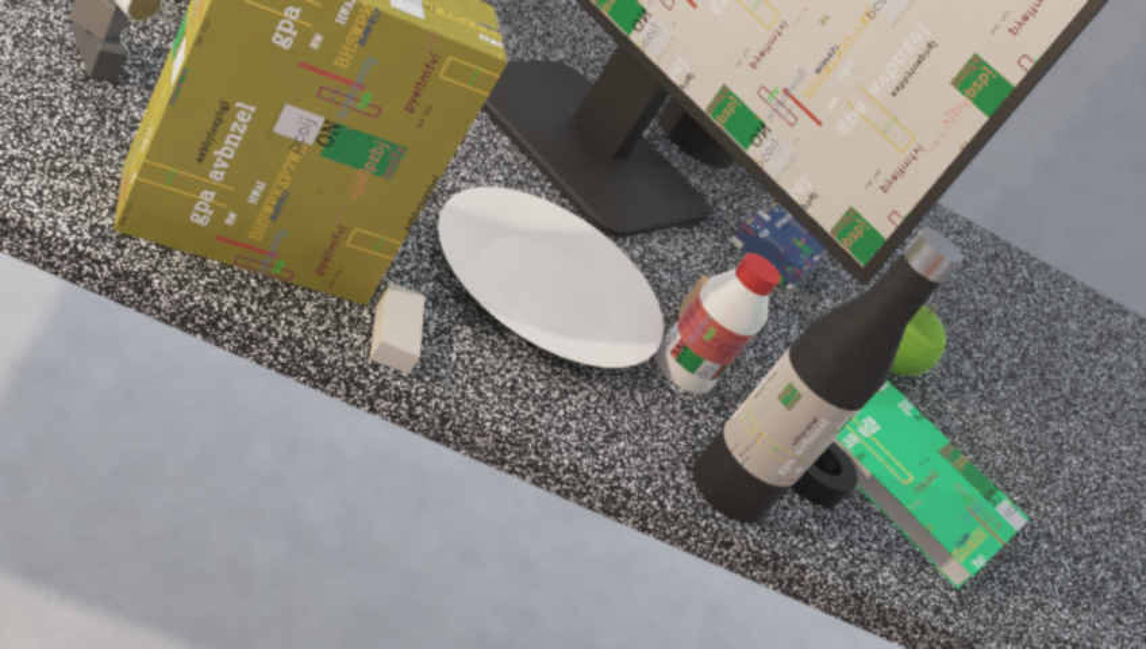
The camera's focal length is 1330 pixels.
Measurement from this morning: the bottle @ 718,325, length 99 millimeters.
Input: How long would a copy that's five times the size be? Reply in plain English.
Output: That comes to 495 millimeters.
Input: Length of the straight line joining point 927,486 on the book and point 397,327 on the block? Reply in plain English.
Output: I get 394 millimeters.
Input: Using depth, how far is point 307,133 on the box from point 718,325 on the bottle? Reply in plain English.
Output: It comes to 295 millimeters.
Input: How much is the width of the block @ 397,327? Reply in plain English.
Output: 26 millimeters
